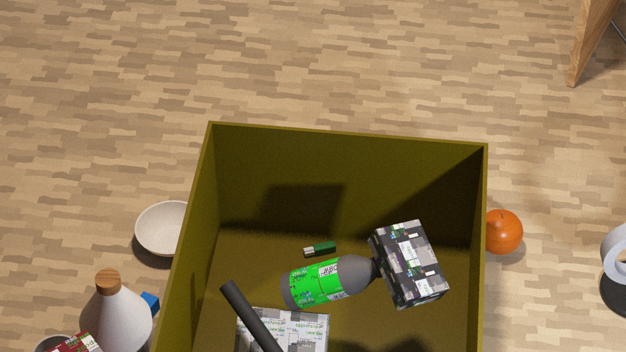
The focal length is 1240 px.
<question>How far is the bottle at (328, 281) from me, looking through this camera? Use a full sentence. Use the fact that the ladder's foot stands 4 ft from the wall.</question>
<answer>The bottle at (328, 281) sits 5 ft from the camera.</answer>
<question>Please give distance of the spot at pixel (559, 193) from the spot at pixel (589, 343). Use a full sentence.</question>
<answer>The spot at pixel (559, 193) and the spot at pixel (589, 343) are 1 ft apart.</answer>
